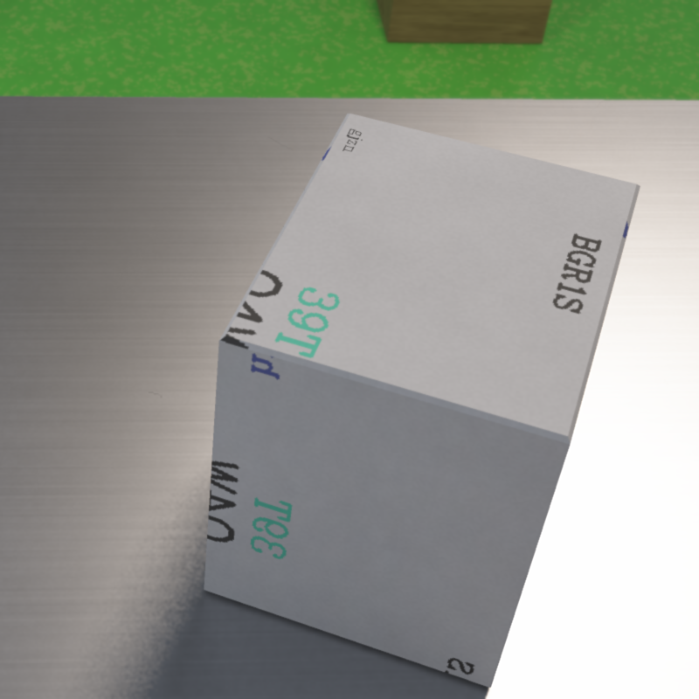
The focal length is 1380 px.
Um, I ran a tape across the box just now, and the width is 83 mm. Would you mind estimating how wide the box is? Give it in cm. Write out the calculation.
True size: about 8.3 cm (as stated)
So the width is 8.3 cm.
